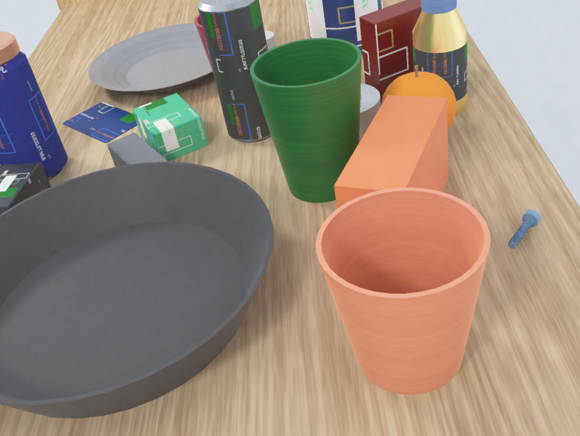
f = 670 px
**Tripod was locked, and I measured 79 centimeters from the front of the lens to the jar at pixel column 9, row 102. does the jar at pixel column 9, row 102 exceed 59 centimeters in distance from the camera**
yes

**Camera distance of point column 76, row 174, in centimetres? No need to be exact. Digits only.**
87

